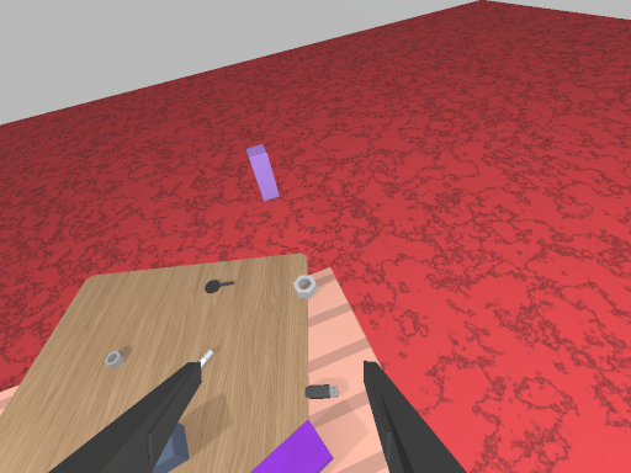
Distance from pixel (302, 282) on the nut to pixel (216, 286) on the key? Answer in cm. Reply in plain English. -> The Euclidean distance from pixel (216, 286) on the key to pixel (302, 282) on the nut measures 14.9cm.
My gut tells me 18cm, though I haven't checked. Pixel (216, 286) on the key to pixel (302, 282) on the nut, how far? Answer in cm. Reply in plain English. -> A straight line from pixel (216, 286) on the key to pixel (302, 282) on the nut would be 14.9cm long.
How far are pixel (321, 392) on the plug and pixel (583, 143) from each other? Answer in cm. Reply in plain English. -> A straight line from pixel (321, 392) on the plug to pixel (583, 143) would be 228cm long.
